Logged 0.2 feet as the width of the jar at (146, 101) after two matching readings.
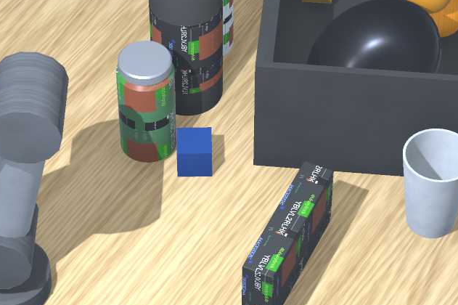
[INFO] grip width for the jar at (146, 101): 0.2 feet.
